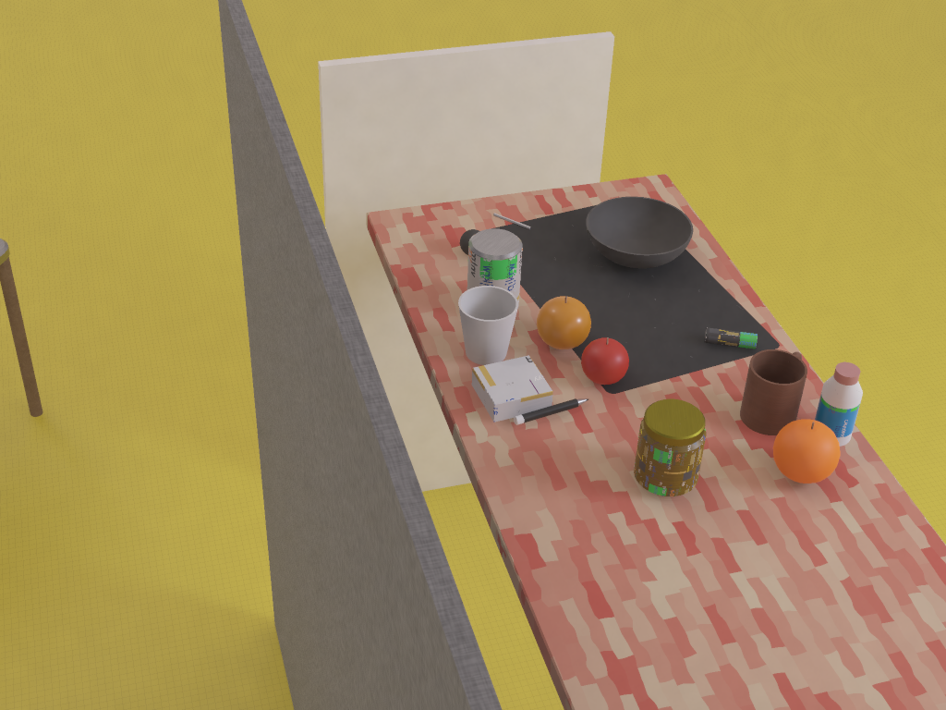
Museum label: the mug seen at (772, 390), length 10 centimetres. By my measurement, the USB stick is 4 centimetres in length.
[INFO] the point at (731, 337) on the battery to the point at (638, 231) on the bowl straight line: 27 centimetres
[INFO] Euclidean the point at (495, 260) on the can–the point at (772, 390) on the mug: 38 centimetres
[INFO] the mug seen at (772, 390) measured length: 10 centimetres
